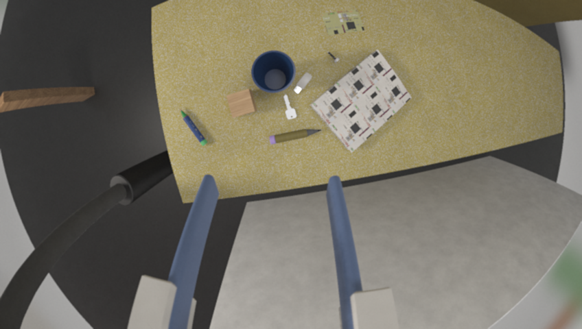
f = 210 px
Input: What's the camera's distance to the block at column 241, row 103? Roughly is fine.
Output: Roughly 37 centimeters.
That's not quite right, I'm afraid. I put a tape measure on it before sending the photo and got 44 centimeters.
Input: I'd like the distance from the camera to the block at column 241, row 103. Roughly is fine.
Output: 44 centimeters.
